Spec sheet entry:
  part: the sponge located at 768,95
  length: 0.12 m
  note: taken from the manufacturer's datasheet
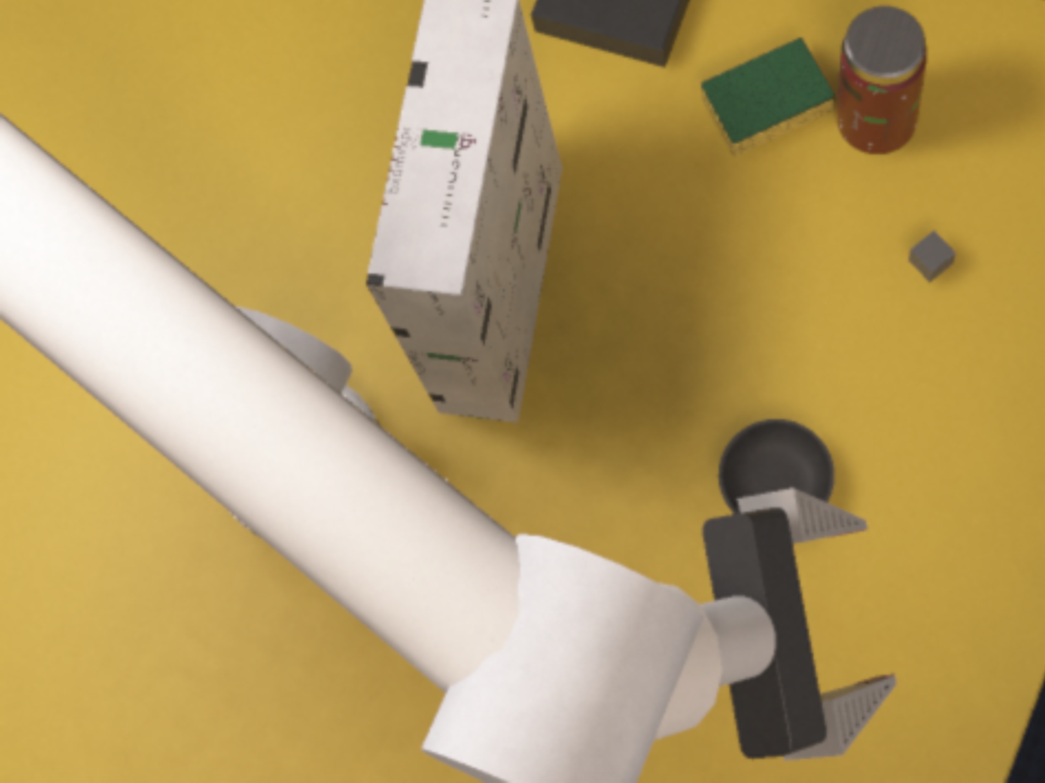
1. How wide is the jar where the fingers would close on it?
0.08 m wide.
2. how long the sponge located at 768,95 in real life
0.12 m.
